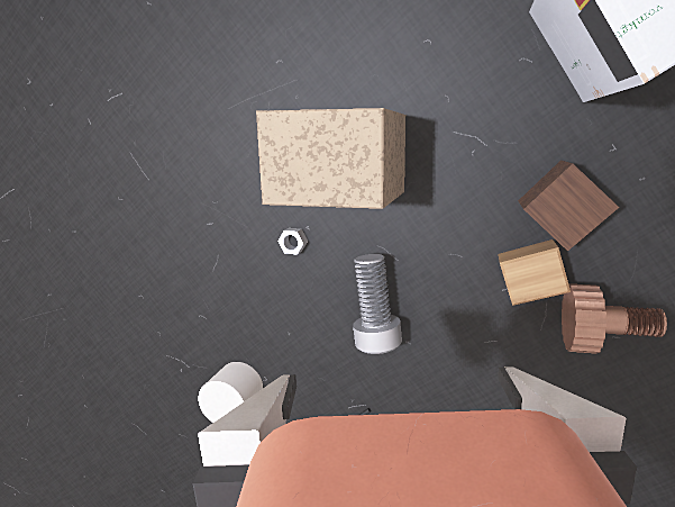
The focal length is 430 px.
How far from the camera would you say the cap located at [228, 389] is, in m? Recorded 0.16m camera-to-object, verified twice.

0.16

